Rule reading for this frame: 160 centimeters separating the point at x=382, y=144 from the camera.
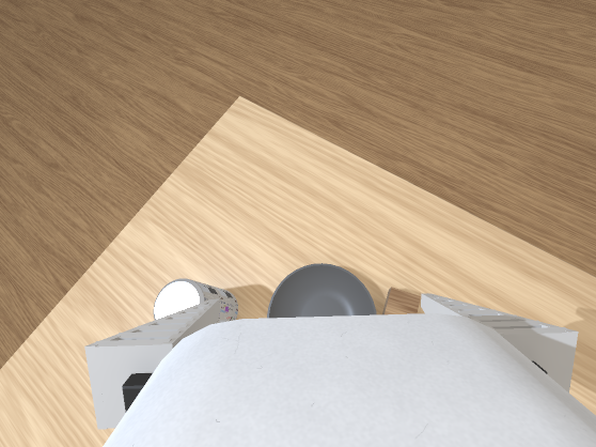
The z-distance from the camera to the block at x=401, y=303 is 43.1 centimeters.
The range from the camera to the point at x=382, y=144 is 160 centimeters.
